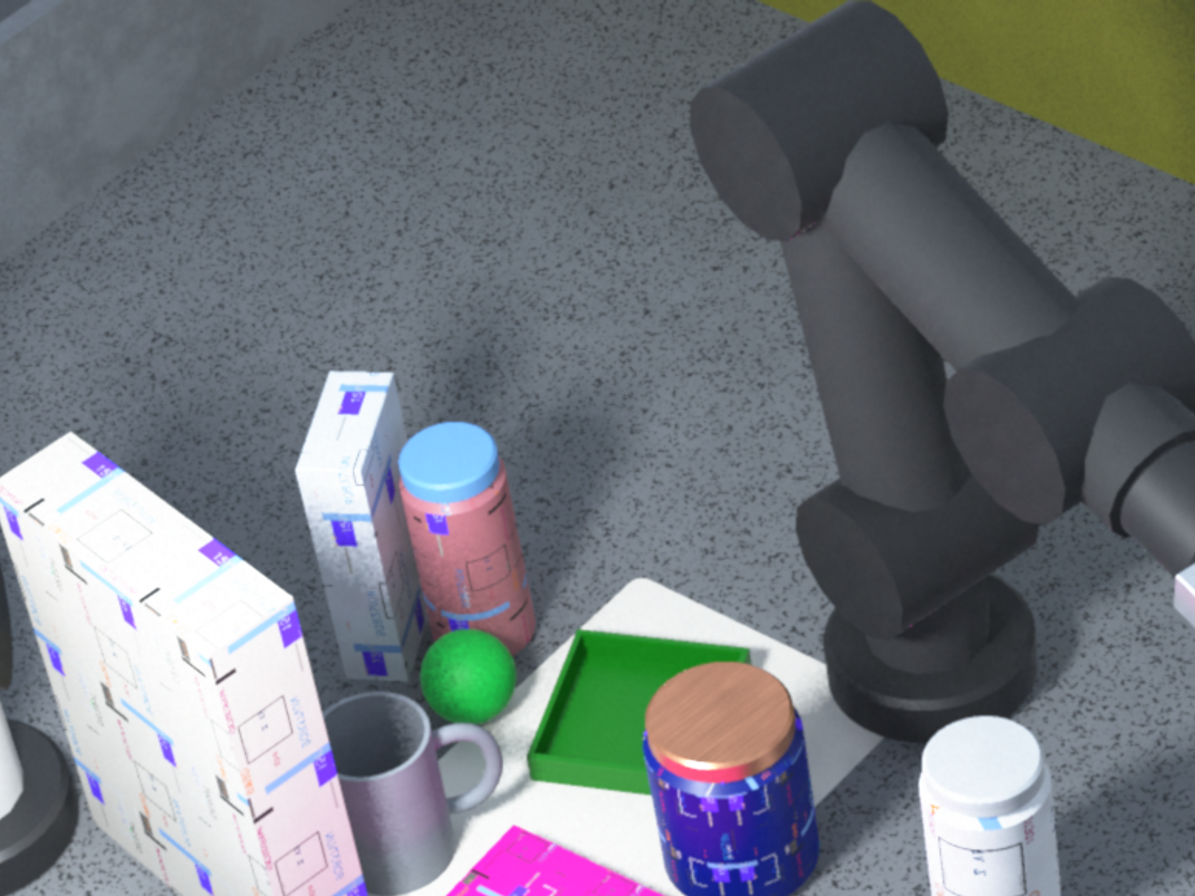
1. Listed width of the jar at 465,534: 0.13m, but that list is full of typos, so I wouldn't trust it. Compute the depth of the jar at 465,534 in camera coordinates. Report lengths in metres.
2.43m
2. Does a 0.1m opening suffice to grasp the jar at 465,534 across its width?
yes
